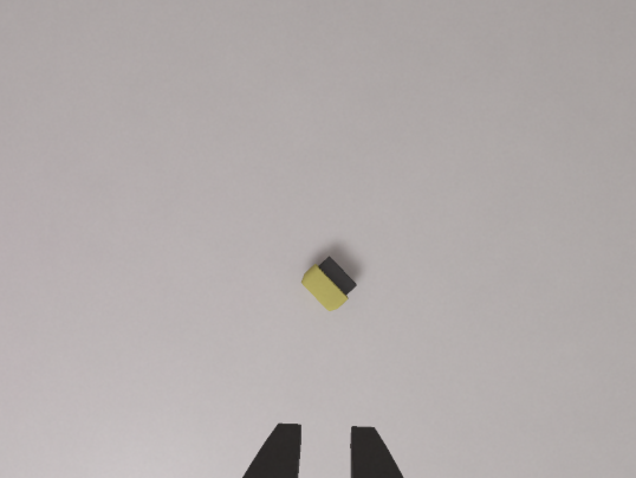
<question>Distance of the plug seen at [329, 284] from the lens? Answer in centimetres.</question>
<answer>38.8 cm</answer>
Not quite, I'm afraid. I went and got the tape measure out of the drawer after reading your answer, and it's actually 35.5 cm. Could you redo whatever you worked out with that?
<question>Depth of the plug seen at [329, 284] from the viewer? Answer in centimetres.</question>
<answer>35.5 cm</answer>
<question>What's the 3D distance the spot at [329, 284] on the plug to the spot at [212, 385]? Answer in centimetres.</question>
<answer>11.3 cm</answer>
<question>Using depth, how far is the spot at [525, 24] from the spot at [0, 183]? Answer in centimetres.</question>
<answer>36.8 cm</answer>
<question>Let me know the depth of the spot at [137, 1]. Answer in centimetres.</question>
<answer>34.7 cm</answer>
